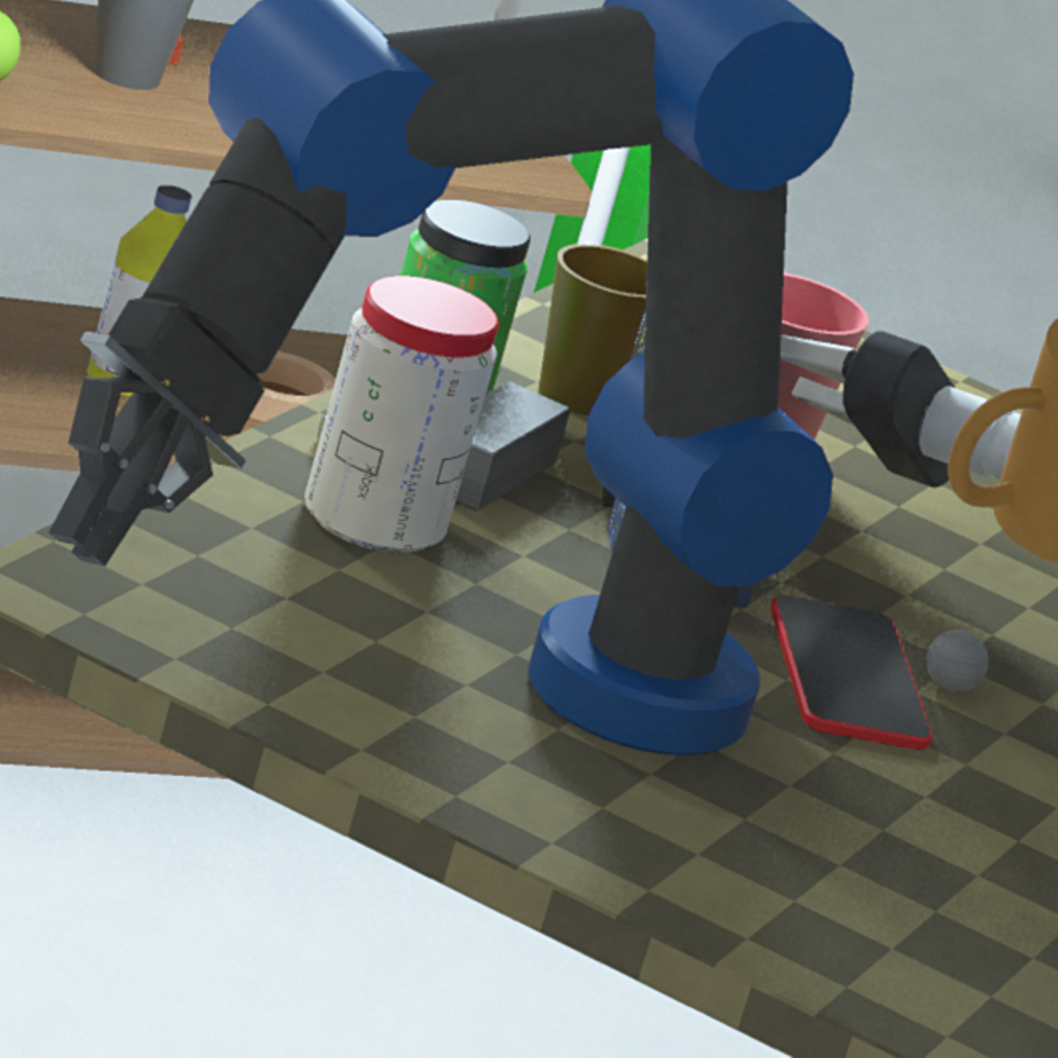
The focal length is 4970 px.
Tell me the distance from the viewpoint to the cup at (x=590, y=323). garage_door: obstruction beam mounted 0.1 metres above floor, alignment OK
Maybe 3.08 metres.
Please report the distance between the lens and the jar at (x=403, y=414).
It's roughly 2.81 metres from the lens.
